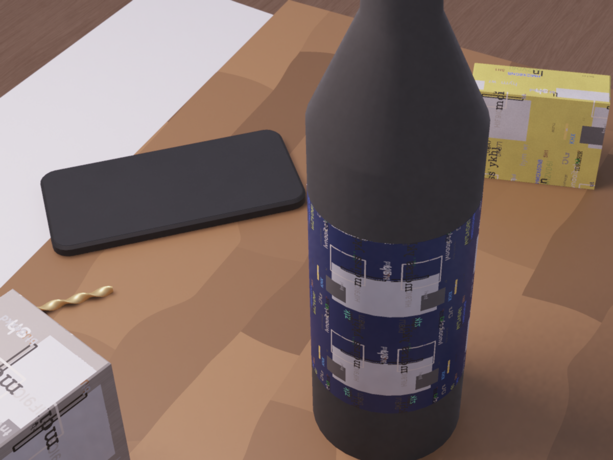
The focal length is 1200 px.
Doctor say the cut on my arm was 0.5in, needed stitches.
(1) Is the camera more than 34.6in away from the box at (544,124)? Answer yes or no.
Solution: No.
